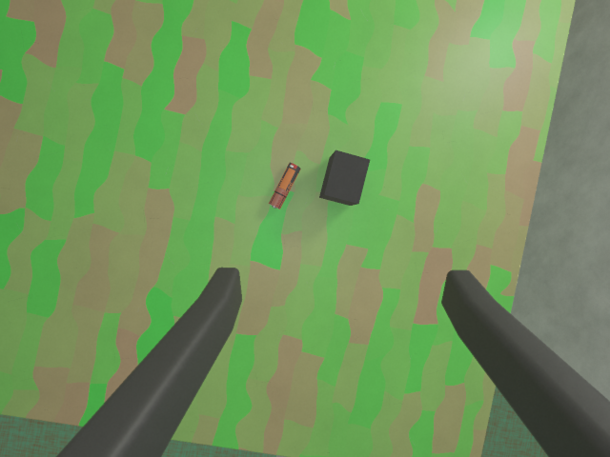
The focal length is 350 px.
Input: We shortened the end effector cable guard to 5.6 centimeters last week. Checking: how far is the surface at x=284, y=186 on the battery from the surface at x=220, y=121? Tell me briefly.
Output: Around 9.9 centimeters, point to point.
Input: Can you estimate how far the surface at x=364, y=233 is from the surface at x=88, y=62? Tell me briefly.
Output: Approximately 34.4 centimeters.
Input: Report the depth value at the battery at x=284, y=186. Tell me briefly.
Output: 37.2 centimeters.
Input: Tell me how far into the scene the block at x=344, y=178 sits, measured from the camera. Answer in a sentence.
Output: The depth is 35 centimeters.
